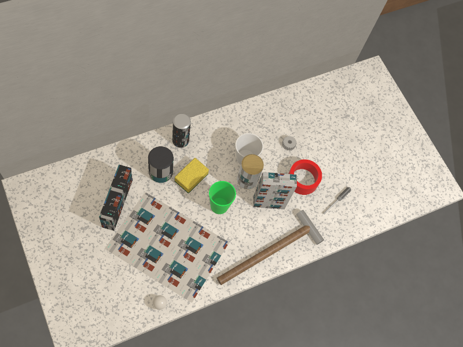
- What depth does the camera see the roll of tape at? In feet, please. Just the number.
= 6.1
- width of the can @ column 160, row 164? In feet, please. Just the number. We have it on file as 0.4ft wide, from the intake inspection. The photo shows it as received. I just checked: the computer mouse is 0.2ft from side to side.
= 0.4
